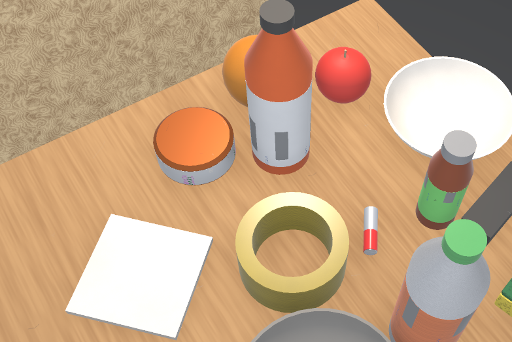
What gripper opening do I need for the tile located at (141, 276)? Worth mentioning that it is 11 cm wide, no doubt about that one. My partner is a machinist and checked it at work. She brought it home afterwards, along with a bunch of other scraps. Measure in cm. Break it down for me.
Real size ~ 11.0 cm (as stated)
Answer: 11.0 cm
